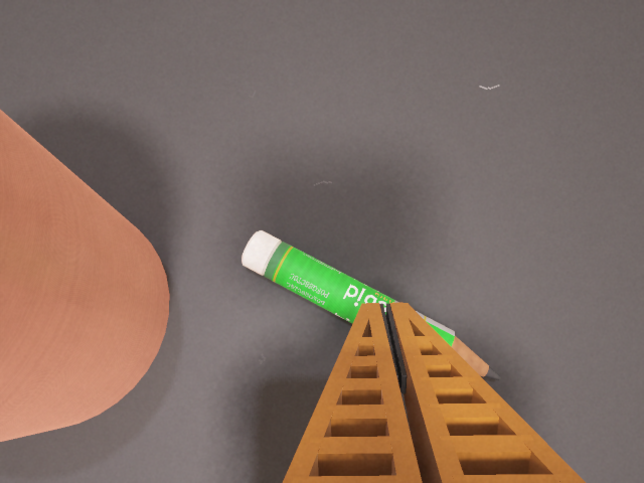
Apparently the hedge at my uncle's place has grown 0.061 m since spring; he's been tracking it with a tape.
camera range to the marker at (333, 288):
0.164 m
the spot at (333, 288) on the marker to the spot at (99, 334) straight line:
0.075 m
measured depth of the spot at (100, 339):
0.121 m
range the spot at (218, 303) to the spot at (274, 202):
0.044 m
